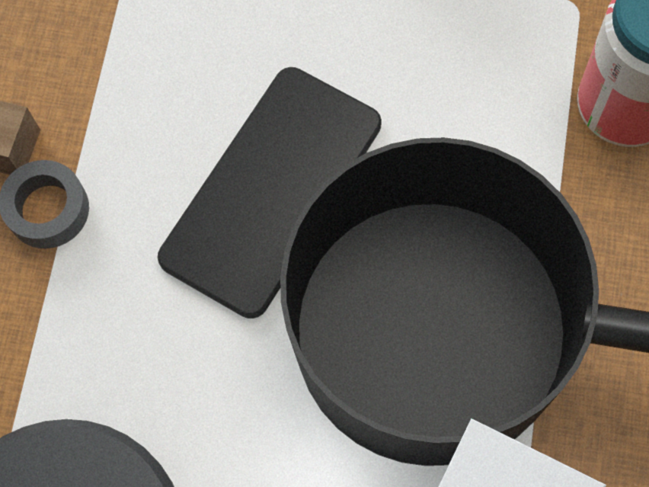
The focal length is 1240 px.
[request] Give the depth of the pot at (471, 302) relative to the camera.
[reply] 75.1 centimeters
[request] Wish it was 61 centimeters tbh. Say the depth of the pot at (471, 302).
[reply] 75.1 centimeters
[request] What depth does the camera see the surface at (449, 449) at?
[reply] 65.8 centimeters
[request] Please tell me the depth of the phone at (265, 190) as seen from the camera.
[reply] 77.4 centimeters
